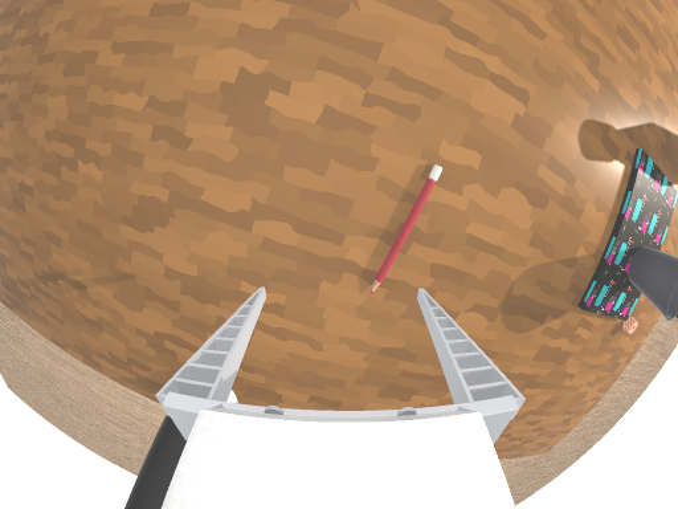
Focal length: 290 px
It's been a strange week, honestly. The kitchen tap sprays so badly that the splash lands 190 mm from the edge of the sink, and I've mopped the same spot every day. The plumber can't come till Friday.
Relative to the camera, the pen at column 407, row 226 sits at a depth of 227 mm.
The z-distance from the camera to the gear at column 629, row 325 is 279 mm.
